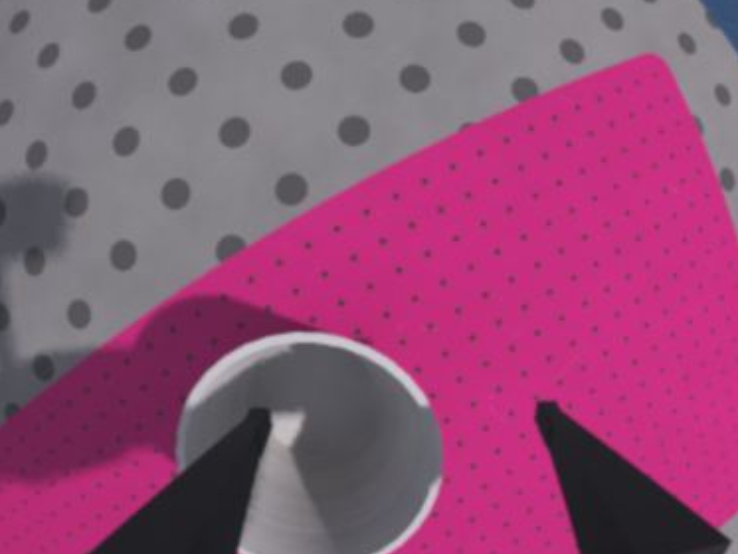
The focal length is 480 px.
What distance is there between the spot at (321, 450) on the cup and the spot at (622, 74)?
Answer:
0.258 m
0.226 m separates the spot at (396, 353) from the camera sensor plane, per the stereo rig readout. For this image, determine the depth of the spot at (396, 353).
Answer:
0.226 m
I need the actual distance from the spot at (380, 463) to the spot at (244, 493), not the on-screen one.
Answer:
0.087 m
